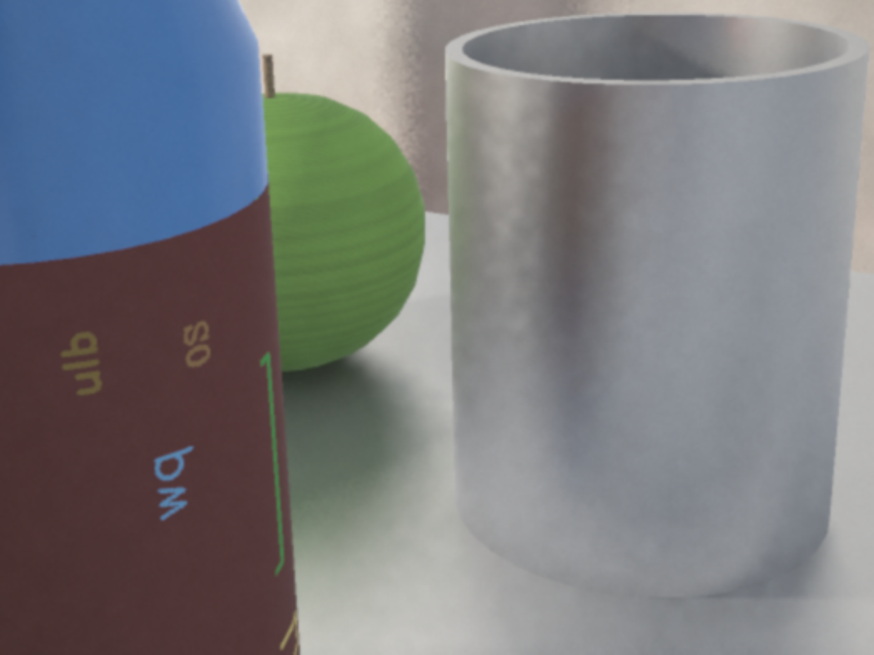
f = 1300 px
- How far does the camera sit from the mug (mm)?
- 205 mm.
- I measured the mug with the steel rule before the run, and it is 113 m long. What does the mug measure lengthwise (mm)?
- Roughly 113 mm. The 113 m figure must have the wrong number or unit.
